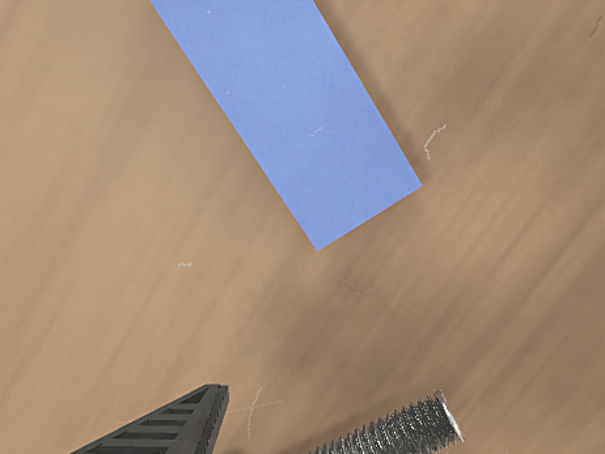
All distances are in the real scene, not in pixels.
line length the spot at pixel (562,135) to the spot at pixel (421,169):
0.039 m.
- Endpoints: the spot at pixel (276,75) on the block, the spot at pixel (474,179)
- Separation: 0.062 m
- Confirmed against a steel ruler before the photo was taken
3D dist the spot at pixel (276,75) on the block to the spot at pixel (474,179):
0.062 m.
